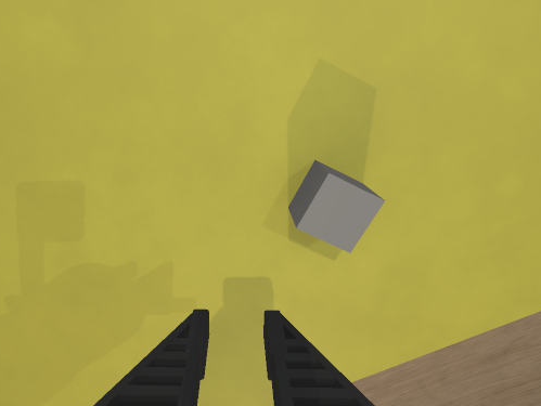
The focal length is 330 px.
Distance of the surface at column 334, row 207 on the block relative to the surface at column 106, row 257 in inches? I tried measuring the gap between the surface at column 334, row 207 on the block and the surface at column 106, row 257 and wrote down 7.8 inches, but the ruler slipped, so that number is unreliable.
About 6.4 inches
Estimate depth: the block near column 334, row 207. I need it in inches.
About 7.5 inches
